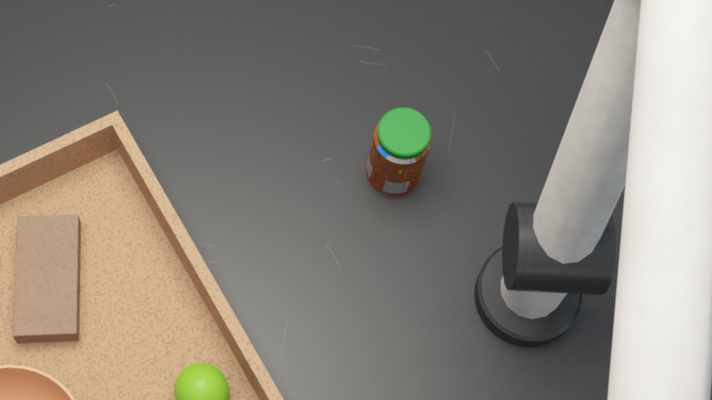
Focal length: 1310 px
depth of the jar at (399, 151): 1544 millimeters
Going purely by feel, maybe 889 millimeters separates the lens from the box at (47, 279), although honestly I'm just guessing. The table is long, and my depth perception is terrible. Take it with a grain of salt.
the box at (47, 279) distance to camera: 1544 millimeters
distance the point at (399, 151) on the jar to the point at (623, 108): 411 millimeters
